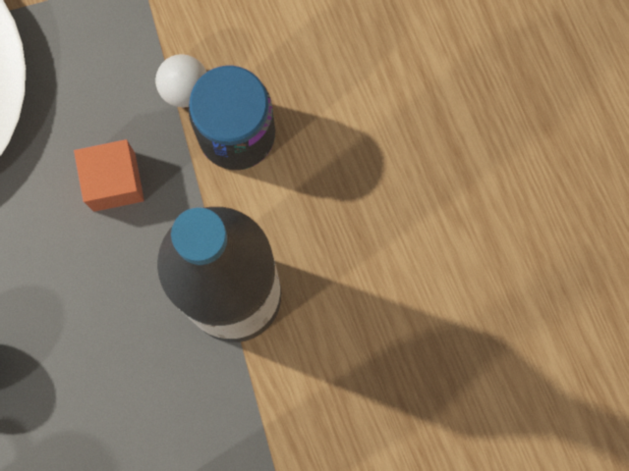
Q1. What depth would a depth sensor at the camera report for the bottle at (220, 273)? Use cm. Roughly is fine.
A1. It's 71 cm away.

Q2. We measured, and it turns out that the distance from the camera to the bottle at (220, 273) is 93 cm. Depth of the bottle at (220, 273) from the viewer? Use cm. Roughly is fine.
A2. That's 93 cm.

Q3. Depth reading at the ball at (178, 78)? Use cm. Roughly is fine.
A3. That's 122 cm.

